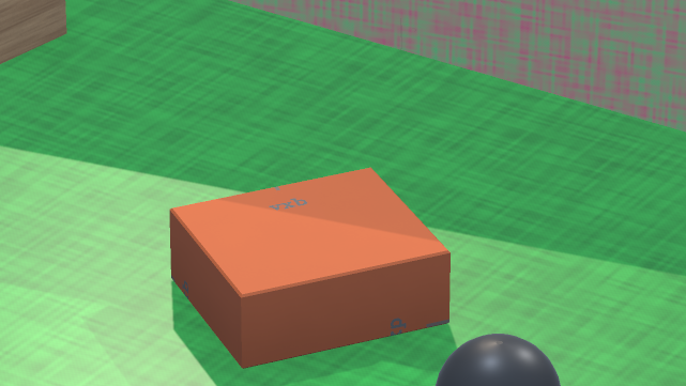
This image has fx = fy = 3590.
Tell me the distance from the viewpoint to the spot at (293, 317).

4.2ft.

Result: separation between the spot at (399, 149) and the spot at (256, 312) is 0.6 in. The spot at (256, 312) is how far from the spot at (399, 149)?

It looks closer to 0.6ft, so I'd double-check that 0.6 in.

